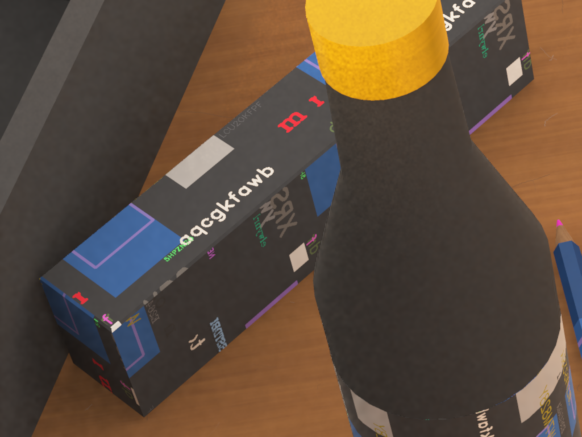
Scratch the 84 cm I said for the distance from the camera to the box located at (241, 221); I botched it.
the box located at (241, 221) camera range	77.6 cm.
